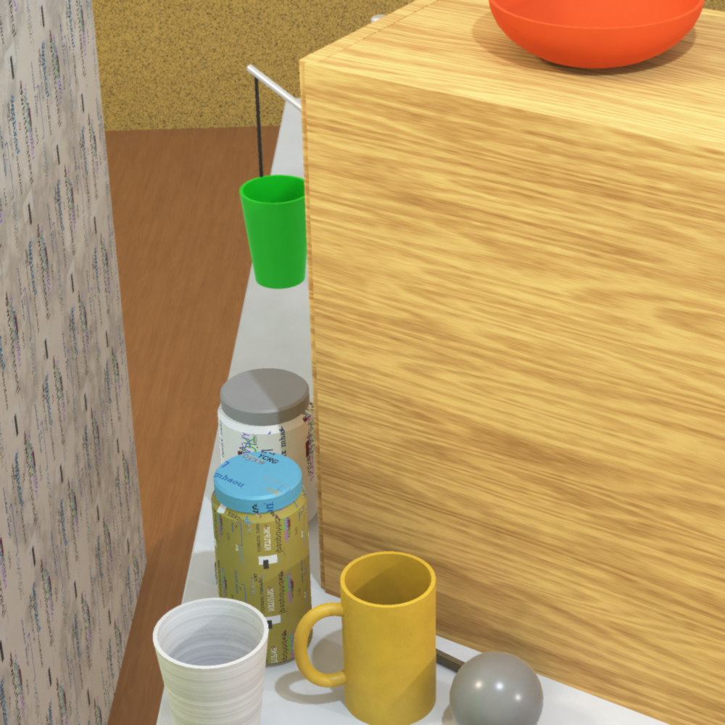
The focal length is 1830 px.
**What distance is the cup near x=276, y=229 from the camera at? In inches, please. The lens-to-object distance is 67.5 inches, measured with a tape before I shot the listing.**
67.5 inches, going by the figure you gave.

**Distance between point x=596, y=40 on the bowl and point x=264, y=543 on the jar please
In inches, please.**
Straight line: 17 inches.

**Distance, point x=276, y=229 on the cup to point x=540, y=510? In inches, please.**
I get 20.3 inches.

